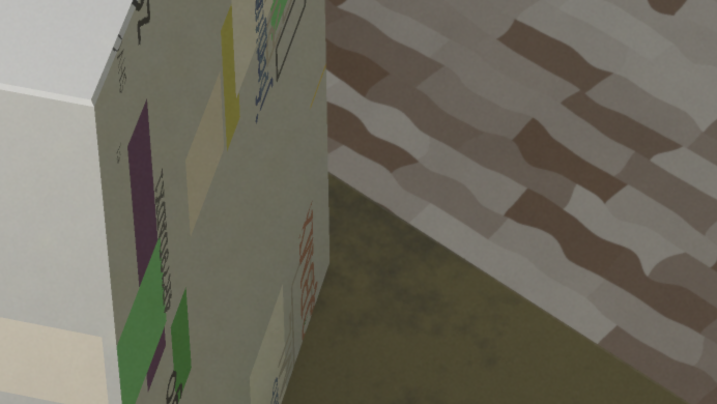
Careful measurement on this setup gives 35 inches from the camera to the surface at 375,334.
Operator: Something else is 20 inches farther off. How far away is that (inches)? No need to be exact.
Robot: 55 inches
